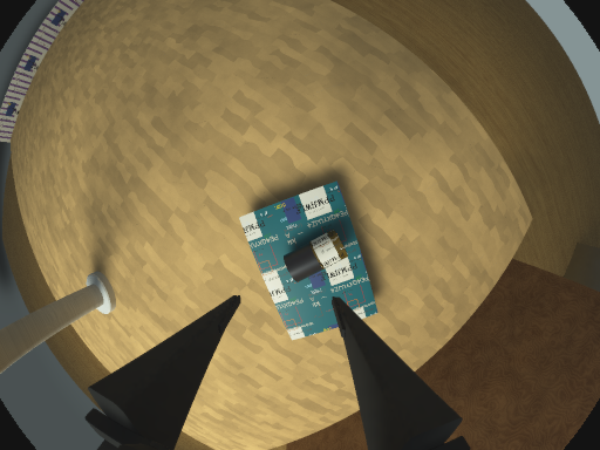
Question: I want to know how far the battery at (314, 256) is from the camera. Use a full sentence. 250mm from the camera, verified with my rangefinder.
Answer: Measured from the camera, the battery at (314, 256) is 250mm away.

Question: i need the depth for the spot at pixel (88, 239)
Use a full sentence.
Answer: The depth of the spot at pixel (88, 239) is 344mm.

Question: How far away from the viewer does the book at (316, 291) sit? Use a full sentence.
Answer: The book at (316, 291) is at a depth of 295mm.

